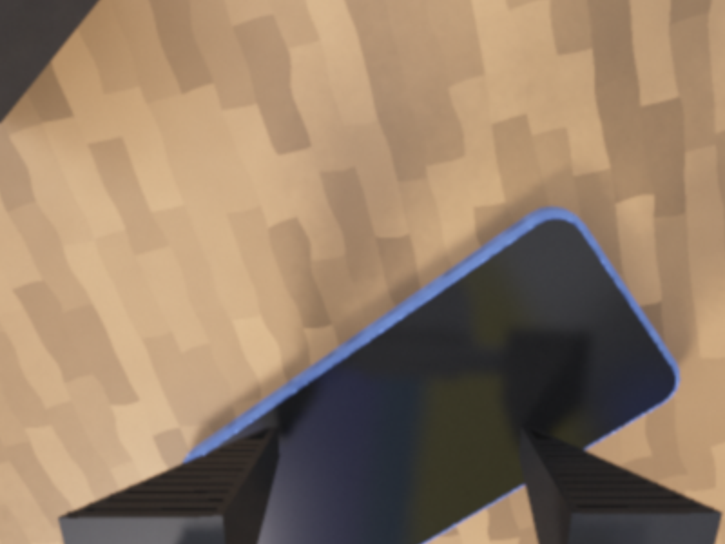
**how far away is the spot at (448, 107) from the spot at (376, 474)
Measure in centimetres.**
11.5

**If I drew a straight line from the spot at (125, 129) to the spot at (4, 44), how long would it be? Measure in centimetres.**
3.1

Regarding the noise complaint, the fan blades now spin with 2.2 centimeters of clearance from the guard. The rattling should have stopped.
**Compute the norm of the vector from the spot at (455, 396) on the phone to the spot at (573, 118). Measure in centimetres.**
8.8

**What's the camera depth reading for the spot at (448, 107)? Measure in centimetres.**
14.2

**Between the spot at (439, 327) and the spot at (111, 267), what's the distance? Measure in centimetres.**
9.9

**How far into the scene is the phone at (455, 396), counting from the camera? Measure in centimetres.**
16

